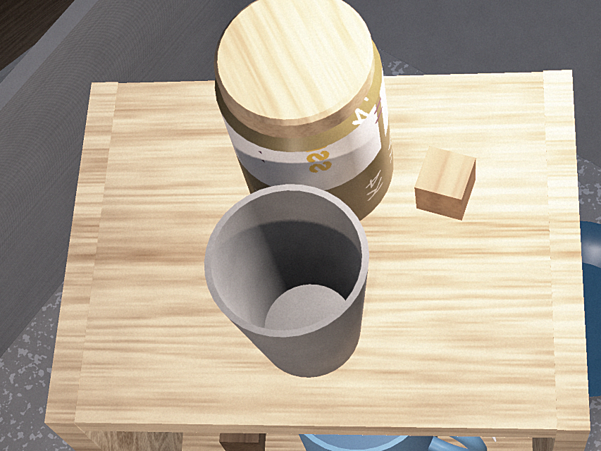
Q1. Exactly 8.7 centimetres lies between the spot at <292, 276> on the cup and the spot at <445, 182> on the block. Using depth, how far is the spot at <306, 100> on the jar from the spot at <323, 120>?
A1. roughly 1.2 centimetres

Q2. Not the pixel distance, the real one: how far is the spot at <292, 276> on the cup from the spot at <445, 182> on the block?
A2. 8.7 centimetres

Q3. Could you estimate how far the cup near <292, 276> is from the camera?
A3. roughly 59.8 centimetres

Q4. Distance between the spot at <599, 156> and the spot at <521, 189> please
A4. roughly 177 centimetres

